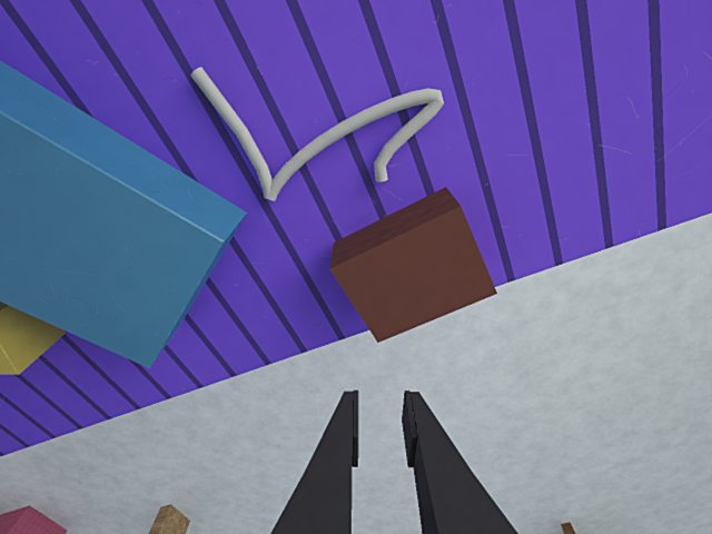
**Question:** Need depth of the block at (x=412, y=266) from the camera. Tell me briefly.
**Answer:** I'd estimate 196 mm.

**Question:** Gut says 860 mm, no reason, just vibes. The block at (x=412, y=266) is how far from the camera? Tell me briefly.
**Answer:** Its depth is about 196 mm.

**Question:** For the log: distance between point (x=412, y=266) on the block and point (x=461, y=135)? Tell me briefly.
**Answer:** Just about 77 mm.

